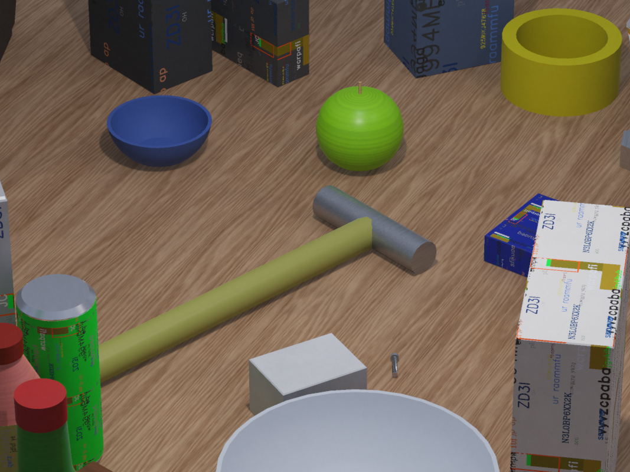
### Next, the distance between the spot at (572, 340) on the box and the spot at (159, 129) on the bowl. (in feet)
2.2

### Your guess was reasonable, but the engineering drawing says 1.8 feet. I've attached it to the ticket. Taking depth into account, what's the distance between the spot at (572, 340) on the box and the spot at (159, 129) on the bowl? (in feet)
1.8

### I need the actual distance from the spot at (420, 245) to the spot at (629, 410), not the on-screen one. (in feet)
0.6

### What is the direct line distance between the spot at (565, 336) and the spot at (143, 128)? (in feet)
1.8

